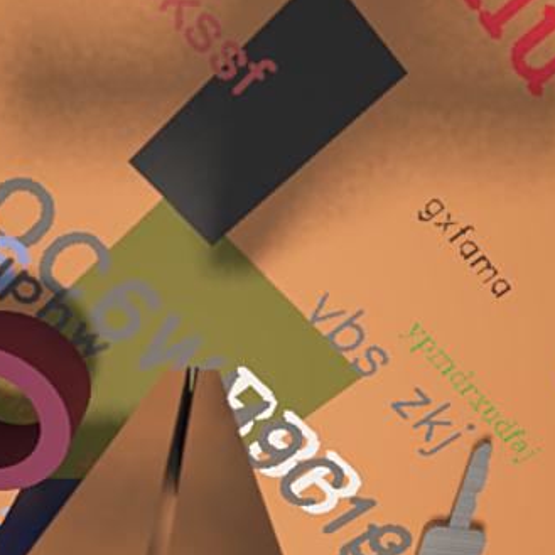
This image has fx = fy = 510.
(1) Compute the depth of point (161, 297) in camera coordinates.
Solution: 14.2 centimeters.
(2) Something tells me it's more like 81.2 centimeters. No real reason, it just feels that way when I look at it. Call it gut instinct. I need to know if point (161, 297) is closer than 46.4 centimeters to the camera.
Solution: Yep.
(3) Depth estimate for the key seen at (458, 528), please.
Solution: 17.6 centimeters.
